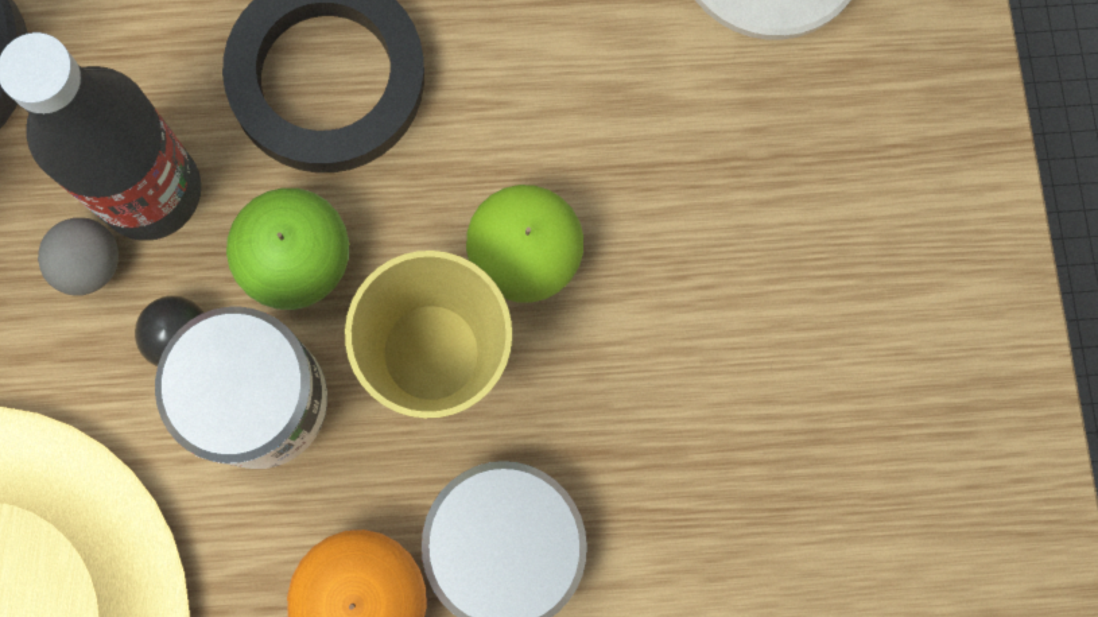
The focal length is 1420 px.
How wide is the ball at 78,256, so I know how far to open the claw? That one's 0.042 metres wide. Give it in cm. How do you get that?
Physical size: about 4.2 cm, as given
So the width is 4.2 cm.
